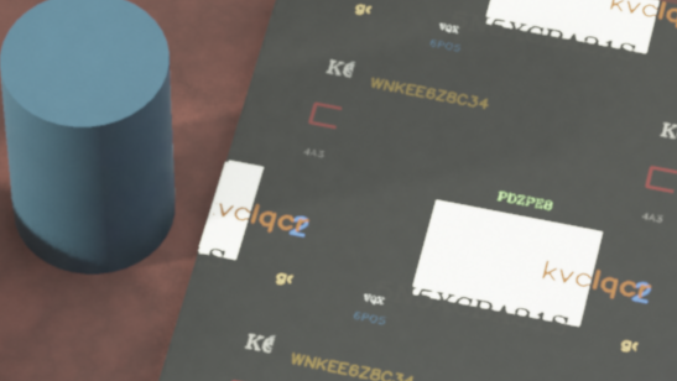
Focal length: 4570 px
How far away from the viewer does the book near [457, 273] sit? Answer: Around 120.7 centimeters.
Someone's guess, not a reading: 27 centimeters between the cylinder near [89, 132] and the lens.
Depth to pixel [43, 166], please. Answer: Around 119.1 centimeters.
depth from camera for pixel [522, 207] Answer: Around 122 centimeters.
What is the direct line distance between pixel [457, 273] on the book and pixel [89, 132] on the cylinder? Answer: Around 10.7 centimeters.
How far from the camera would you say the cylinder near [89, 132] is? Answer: Around 117.4 centimeters.
